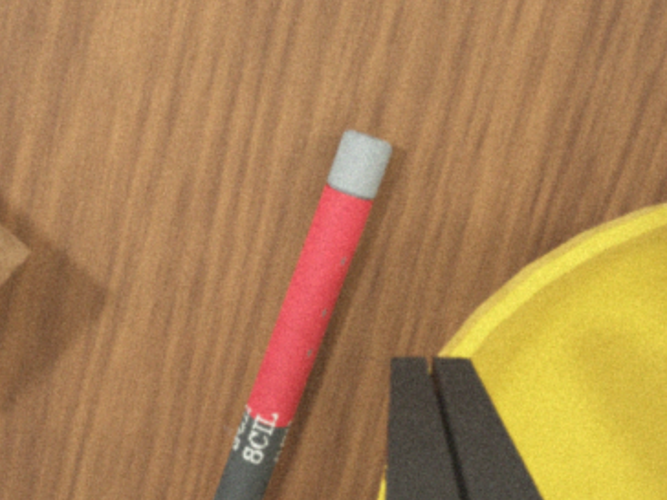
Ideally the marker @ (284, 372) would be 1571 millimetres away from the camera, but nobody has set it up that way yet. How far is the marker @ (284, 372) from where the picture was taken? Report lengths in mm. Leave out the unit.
173

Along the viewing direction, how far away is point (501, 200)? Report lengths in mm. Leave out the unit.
177

